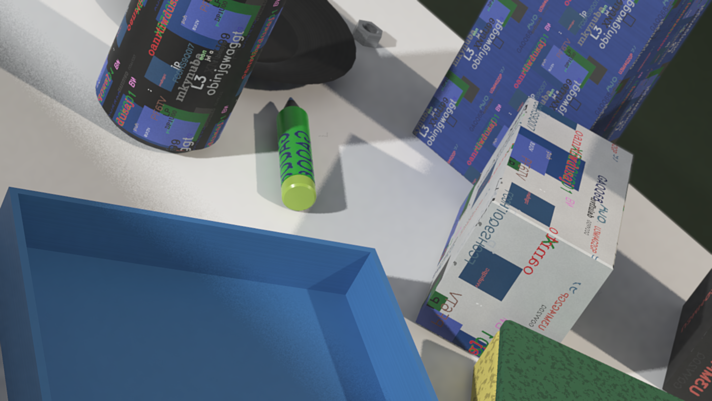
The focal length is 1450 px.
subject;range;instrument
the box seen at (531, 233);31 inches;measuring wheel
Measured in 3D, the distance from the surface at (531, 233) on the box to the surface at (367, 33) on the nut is 13 inches.
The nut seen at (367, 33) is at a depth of 42 inches.
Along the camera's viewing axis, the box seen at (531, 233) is 31 inches out.
